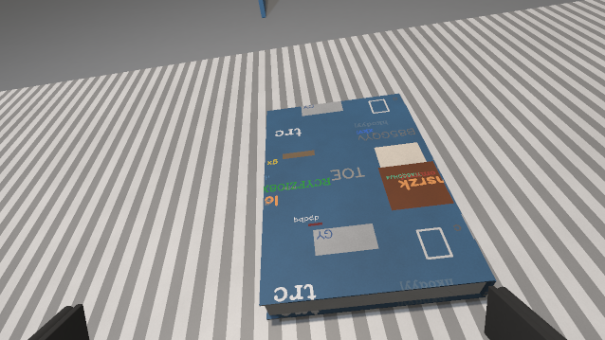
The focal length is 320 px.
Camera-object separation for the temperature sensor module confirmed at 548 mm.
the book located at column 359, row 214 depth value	190 mm
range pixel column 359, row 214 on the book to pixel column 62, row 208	233 mm
